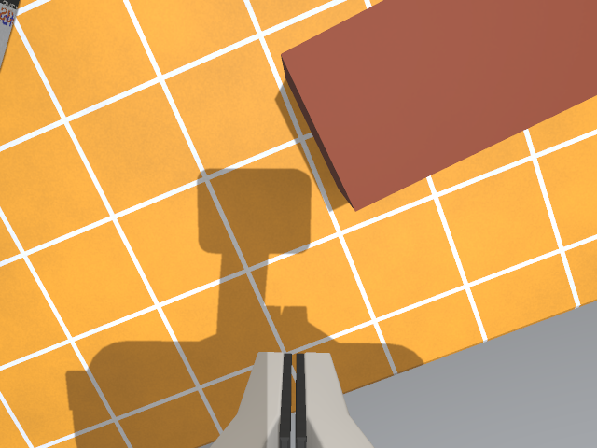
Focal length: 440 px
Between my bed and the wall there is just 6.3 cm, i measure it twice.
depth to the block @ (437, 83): 10.3 cm.
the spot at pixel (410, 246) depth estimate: 15.7 cm.
